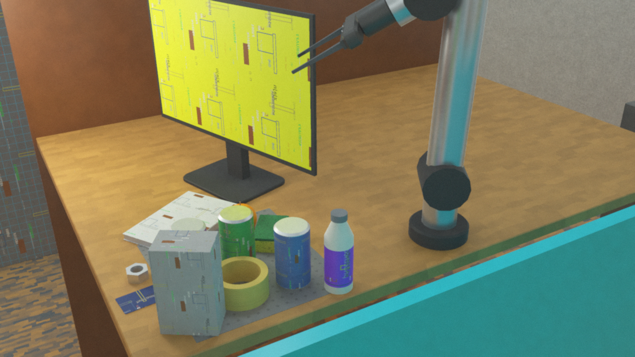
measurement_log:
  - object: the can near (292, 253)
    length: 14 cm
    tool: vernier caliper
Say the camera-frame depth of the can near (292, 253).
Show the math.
Actual size = 14.0 cm (from the question)
Edge pixels: (291, 217), (293, 289)
Size in the image = sqrt((293 - 291)**2 + (289 - 217)**2) = 72 px
Focal length ~ 620 px
Depth = focal length * actual size / size in the image = 620 * 14.0 / 72 = 120.6 cm
